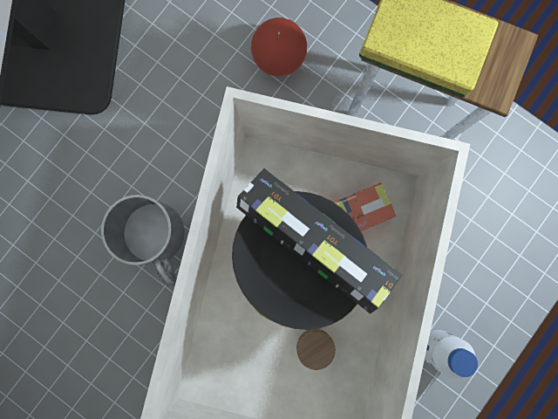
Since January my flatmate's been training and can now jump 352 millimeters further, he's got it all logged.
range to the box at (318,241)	535 millimeters
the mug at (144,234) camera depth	692 millimeters
